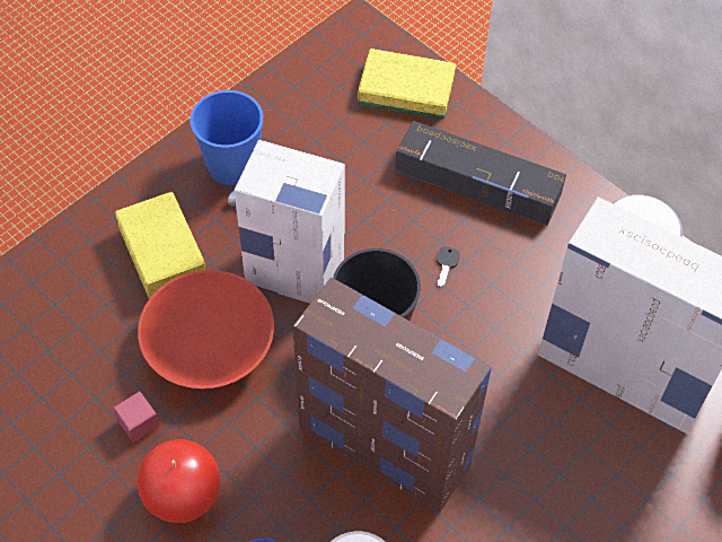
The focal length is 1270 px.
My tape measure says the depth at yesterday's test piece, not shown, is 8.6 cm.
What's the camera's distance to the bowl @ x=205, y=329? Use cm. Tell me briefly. The scene depth at the bowl @ x=205, y=329 is 128.8 cm.
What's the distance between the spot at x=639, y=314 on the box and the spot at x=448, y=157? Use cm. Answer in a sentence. The vector from the spot at x=639, y=314 on the box to the spot at x=448, y=157 has a length of 32.3 cm.
